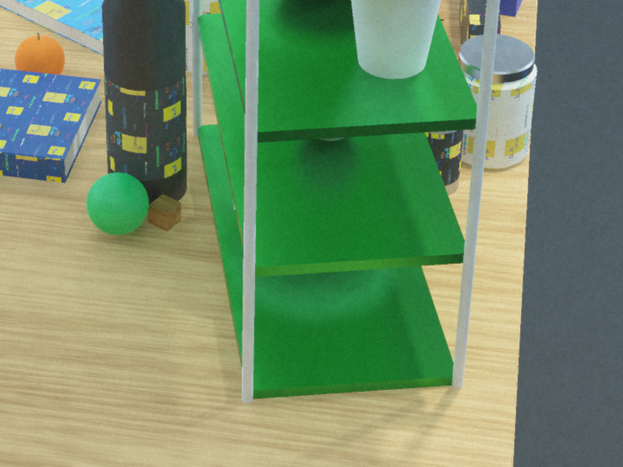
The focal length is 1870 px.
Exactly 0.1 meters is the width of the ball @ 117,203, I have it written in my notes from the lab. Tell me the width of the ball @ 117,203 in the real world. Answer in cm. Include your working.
Real size ~ 10.0 cm (as stated)
There's nothing to calculate: the width is 10.0 cm.
